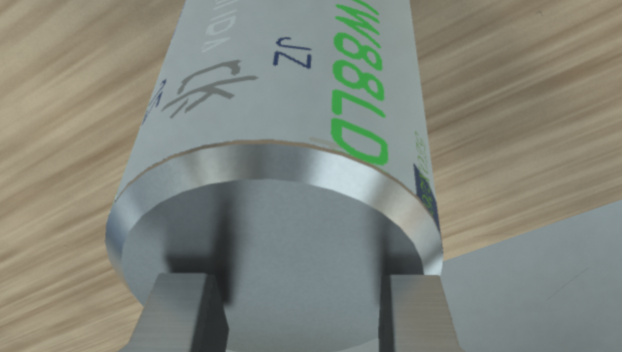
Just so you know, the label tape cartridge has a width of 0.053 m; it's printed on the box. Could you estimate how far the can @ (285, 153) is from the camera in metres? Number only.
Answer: 0.097
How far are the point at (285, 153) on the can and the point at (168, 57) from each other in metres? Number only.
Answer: 0.054
